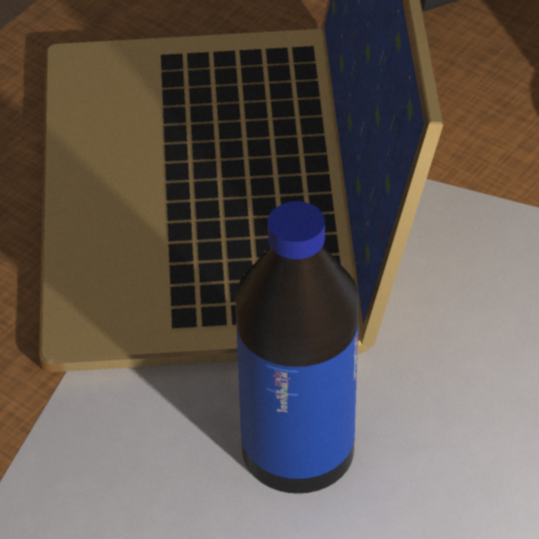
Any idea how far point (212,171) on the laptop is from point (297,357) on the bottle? 290 mm
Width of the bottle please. 66 mm
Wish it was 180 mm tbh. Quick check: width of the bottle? 66 mm
